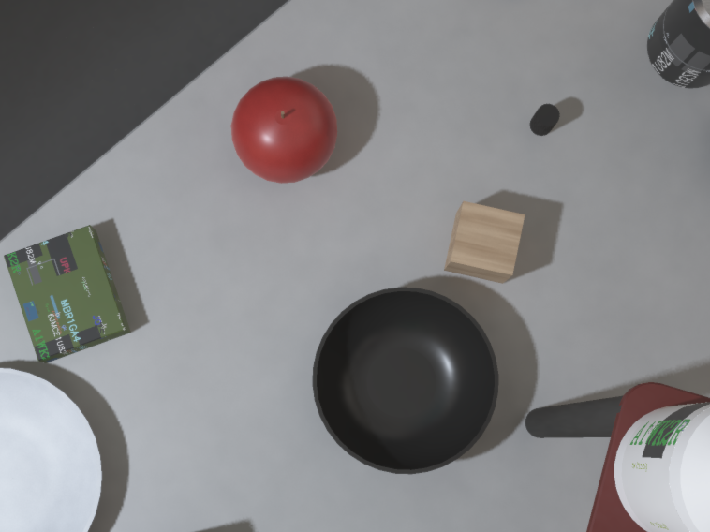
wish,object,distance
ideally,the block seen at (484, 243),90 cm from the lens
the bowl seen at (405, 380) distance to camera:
89.5 cm
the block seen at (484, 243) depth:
87 cm
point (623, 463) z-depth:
59.8 cm
